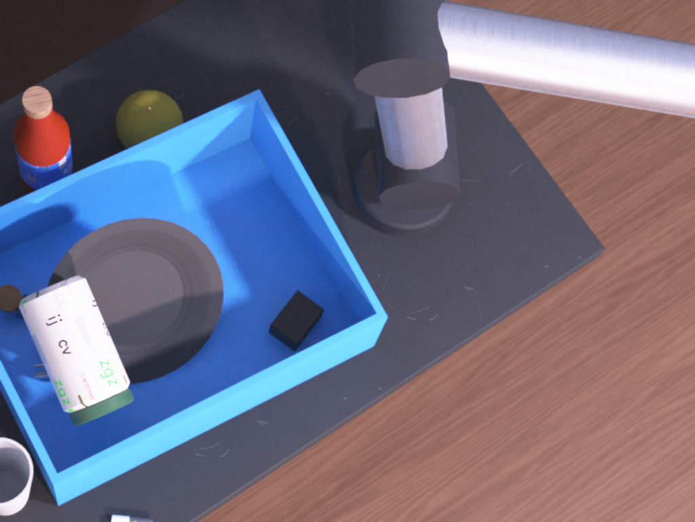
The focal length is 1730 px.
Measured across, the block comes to 4 cm.
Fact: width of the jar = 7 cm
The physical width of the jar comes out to 7 cm.
